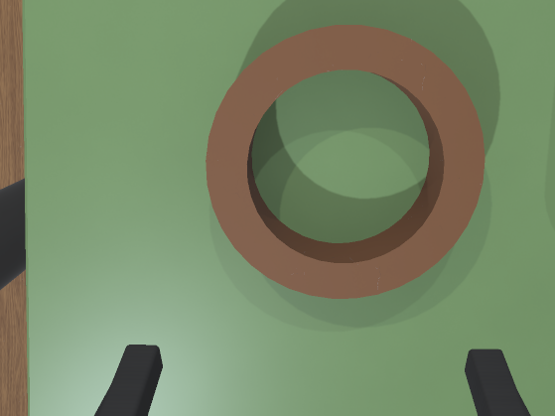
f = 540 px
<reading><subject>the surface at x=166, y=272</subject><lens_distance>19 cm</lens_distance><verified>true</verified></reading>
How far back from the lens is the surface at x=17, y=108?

Approximately 65.7 cm

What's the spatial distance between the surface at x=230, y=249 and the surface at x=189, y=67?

Approximately 6.2 cm

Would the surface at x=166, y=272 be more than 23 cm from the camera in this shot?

No

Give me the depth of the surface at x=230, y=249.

Approximately 18.7 cm

